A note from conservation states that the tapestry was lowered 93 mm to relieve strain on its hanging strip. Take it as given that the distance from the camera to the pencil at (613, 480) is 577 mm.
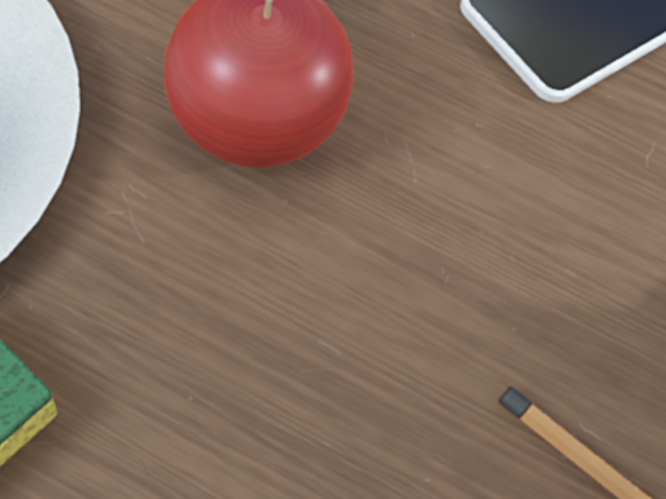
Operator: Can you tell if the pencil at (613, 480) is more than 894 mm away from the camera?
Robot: No
